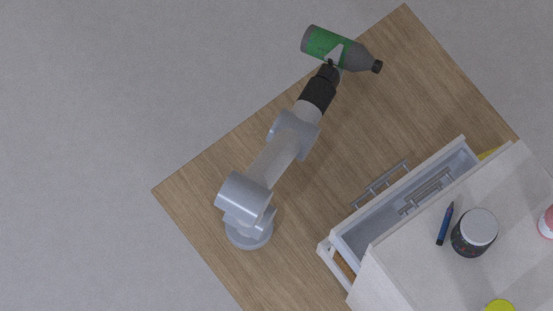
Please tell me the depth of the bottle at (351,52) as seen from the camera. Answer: About 3.22 m
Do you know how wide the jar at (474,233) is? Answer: About 0.07 m
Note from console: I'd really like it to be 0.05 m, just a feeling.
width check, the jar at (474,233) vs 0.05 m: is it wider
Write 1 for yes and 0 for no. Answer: 1
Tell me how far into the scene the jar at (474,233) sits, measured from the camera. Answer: About 2.66 m
